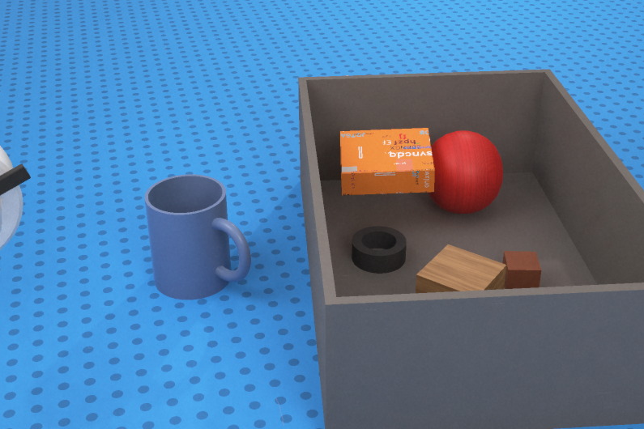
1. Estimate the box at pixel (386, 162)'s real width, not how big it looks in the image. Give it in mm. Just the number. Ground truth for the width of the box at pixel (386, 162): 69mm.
69
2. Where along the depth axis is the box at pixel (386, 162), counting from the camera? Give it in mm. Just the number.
675
